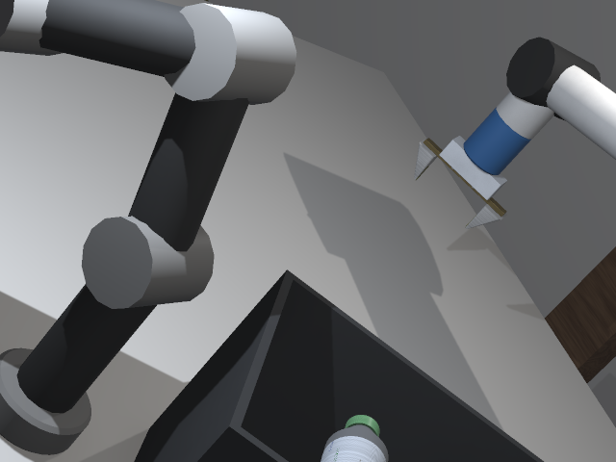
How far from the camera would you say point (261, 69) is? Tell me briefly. 117.5 centimetres, roughly.
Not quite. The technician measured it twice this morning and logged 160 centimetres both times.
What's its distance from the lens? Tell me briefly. 160 centimetres from the camera.
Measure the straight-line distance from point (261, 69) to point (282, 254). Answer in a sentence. I get 95.2 centimetres.
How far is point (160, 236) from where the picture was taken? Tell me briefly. Depth: 165.3 centimetres.
